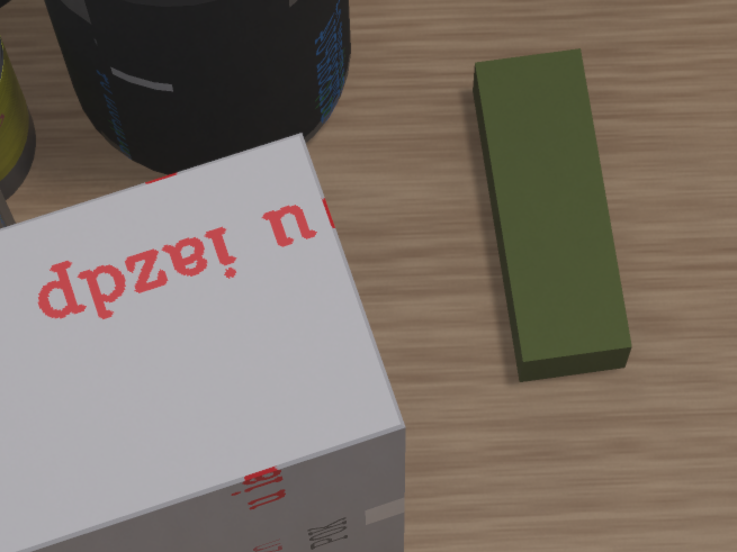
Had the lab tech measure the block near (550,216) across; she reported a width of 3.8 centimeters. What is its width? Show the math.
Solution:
Real span = 3.8 cm (from the question)
There's nothing to calculate: the width is 3.8 cm.
